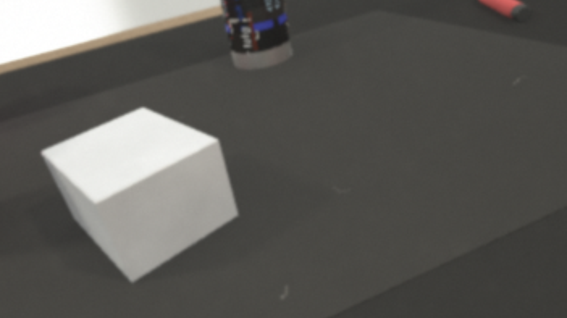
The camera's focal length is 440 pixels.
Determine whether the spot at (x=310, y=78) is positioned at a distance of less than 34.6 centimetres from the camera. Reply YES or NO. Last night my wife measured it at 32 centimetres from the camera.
YES
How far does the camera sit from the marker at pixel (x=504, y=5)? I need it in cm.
The range from the camera to the marker at pixel (x=504, y=5) is 36.4 centimetres.
